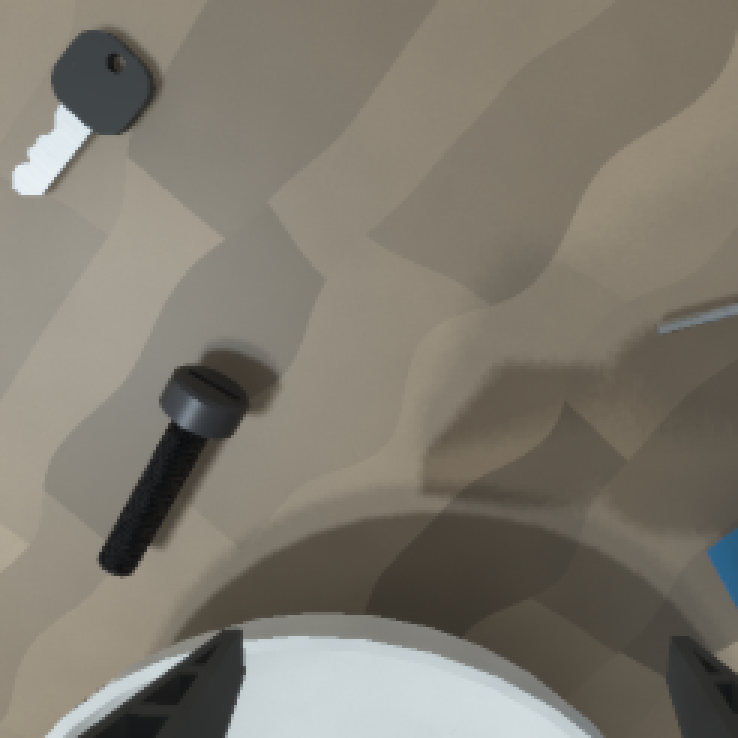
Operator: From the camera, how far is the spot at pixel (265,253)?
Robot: 19.1cm.
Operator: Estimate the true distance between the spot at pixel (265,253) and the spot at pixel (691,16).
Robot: 10.6cm.
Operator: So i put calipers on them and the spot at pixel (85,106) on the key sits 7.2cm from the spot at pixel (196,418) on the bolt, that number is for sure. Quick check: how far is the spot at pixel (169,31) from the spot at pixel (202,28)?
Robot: 0.7cm.
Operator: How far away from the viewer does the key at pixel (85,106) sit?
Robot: 18.5cm.
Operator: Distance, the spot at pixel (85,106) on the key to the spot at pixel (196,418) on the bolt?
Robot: 7.2cm.
